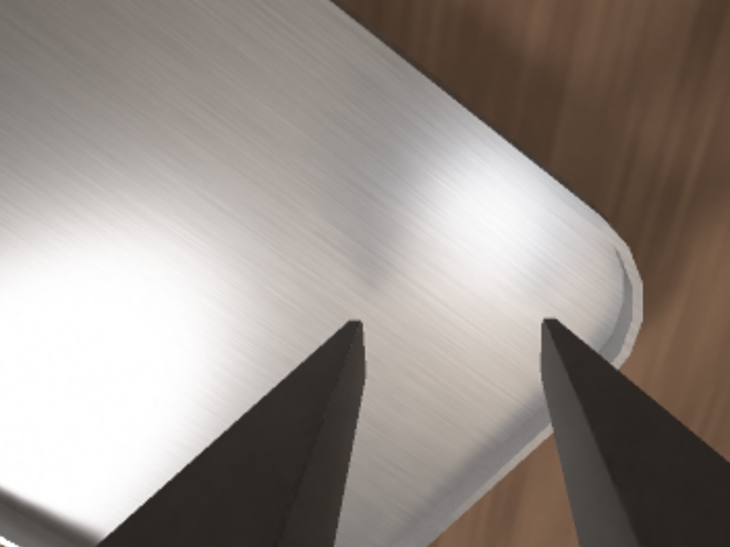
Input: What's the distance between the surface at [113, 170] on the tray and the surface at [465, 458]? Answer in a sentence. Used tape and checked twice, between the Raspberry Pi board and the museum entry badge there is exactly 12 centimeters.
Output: Taking depth into account, the surface at [113, 170] on the tray and the surface at [465, 458] are 10.3 centimeters apart.
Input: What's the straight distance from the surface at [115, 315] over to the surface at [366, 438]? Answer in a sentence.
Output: The segment joining the surface at [115, 315] and the surface at [366, 438] has a length of 6.5 centimeters.
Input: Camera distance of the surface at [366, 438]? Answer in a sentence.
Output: The distance between the lens and the surface at [366, 438] is 14.5 centimeters.
